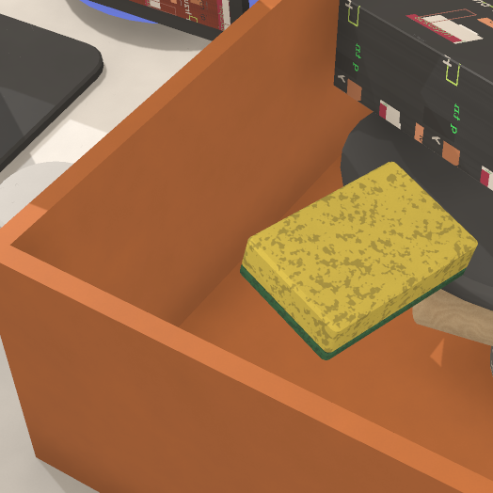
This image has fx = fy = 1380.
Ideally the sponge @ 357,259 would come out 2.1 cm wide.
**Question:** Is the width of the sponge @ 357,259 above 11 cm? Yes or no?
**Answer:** No

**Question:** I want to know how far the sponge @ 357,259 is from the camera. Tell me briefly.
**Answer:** The z-distance from the camera to the sponge @ 357,259 is 71.2 cm.

